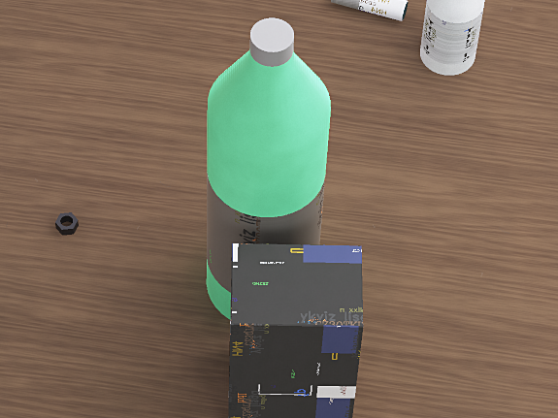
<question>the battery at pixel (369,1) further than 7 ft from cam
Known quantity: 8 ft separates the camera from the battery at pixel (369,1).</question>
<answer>Yes.</answer>
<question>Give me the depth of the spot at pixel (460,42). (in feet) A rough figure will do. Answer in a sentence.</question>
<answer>The camera is 8 ft from the spot at pixel (460,42).</answer>
